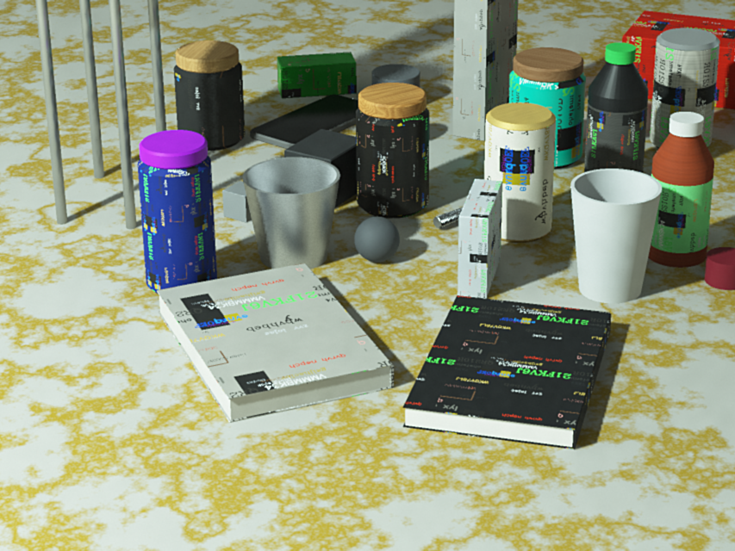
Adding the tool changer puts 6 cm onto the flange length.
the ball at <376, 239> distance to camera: 161 cm.
